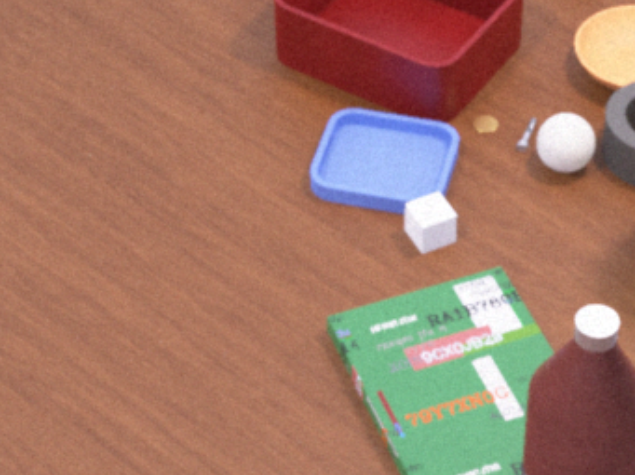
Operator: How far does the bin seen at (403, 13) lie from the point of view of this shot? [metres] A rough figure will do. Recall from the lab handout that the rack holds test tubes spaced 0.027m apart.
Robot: about 2.1m
